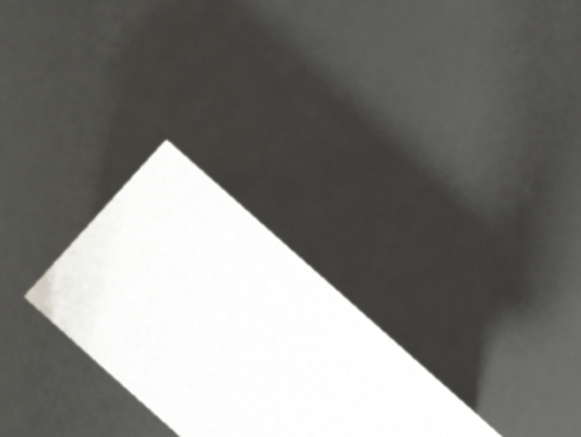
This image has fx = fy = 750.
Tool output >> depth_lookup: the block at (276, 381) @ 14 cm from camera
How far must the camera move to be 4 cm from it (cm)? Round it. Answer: That would be 10 cm.
